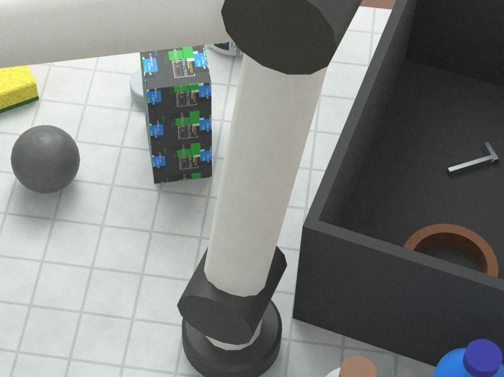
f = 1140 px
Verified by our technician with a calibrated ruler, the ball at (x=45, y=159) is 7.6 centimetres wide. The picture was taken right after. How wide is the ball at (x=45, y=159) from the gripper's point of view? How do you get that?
Actual span = 7.6 cm, as given
Answer: 7.6 cm
